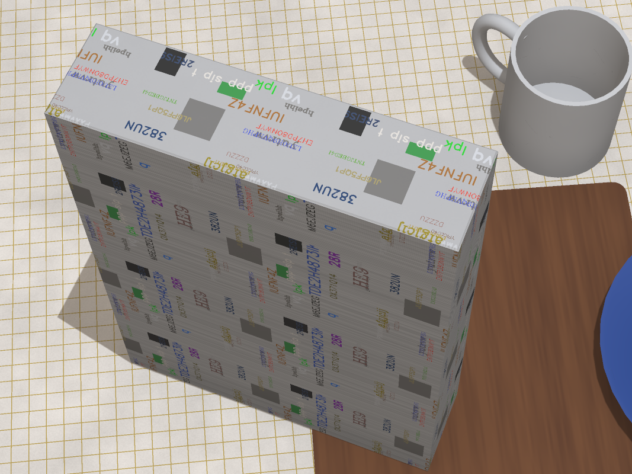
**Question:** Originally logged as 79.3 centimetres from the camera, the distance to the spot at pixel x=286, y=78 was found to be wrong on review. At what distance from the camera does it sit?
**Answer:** Approx. 97.8 centimetres

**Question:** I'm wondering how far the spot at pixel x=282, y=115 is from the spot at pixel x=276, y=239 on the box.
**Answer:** Approx. 6 centimetres

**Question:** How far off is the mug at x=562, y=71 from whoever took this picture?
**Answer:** Approx. 95.4 centimetres

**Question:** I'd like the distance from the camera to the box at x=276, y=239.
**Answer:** Approx. 65 centimetres

